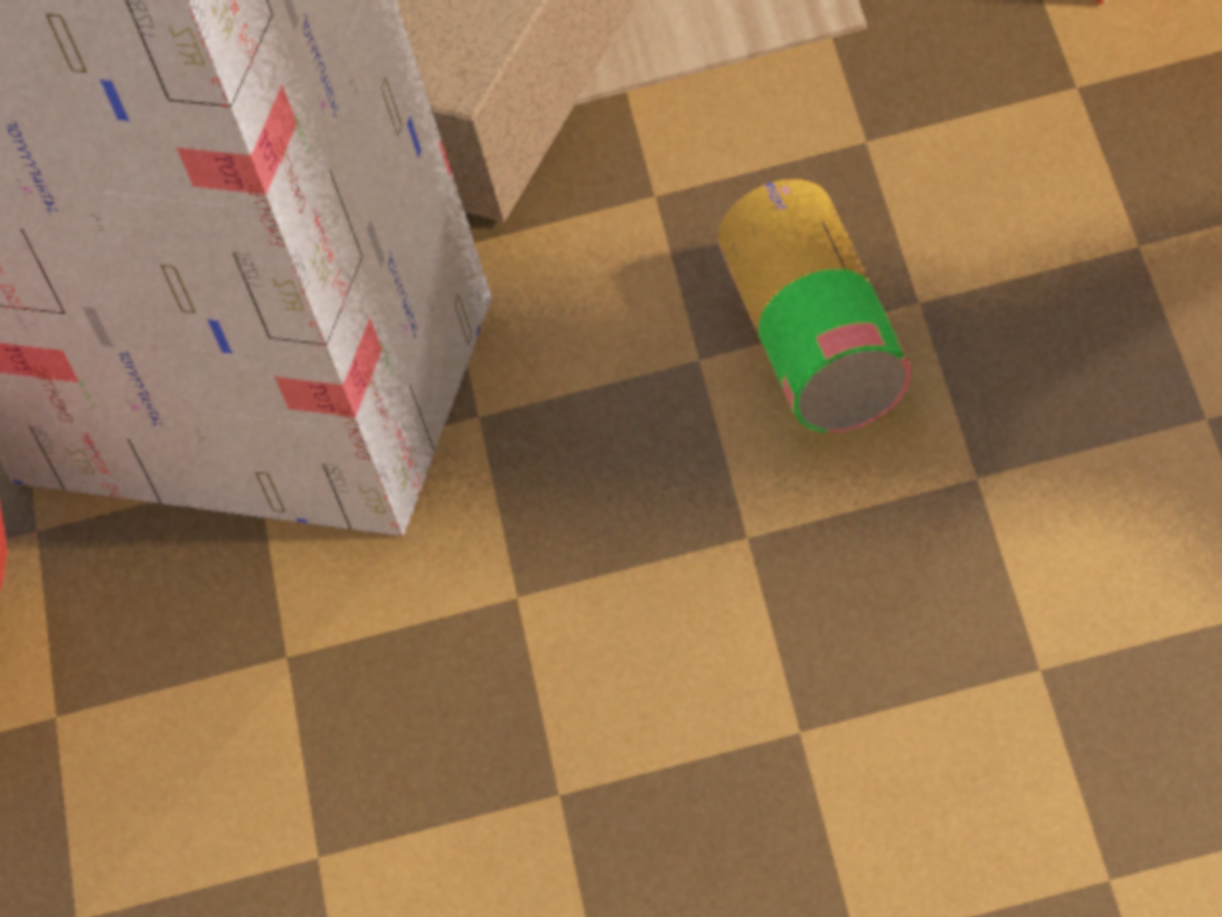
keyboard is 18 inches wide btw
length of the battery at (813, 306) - 2.2 inches
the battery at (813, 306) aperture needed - 1 inch
